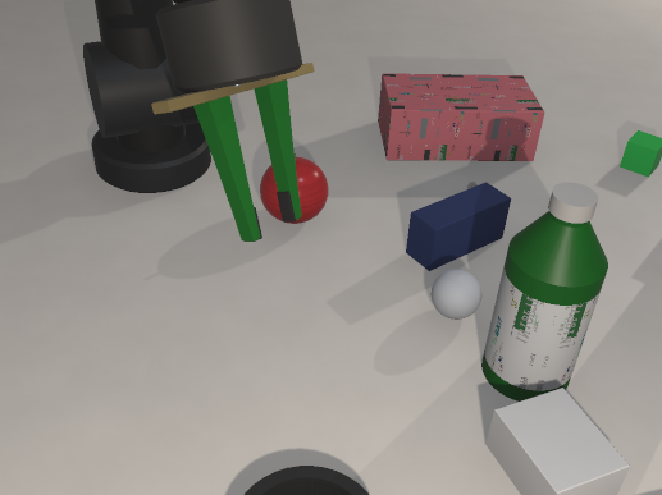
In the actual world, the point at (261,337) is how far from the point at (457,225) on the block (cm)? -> 20.6 centimeters
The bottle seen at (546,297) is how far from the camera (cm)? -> 51.7 centimeters
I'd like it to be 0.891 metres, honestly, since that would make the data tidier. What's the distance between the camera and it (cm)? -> 51.7 centimeters
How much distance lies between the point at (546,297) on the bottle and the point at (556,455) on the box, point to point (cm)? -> 10.5 centimeters
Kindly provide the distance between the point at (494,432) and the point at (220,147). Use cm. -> 27.7 centimeters
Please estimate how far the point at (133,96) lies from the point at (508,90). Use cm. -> 42 centimeters
